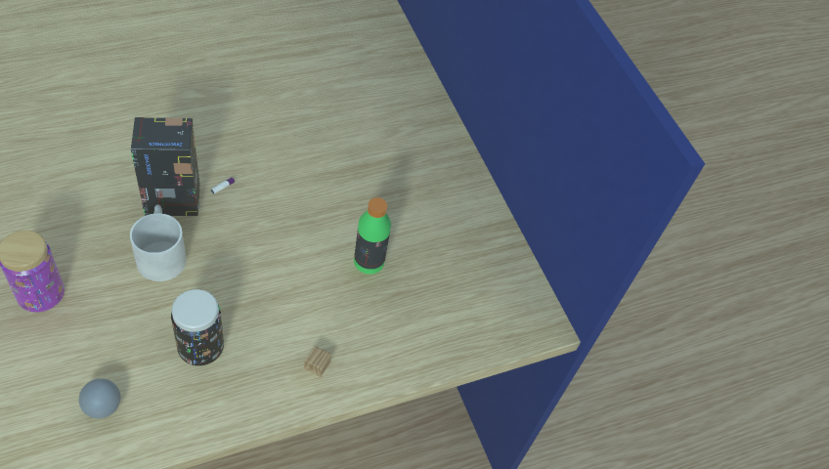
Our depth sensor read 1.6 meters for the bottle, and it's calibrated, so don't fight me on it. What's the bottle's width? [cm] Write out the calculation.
Depth ≈ 160.0 cm (your figure)
Edge pixels: (356, 233), (388, 238)
Size in the image = sqrt((388 - 356)^2 + (238 - 233)^2) = 32 px
Focal length ≈ 860 px
Real size = depth * size in the image / focal length = 160.0 * 32 / 860 = 6.0 cm
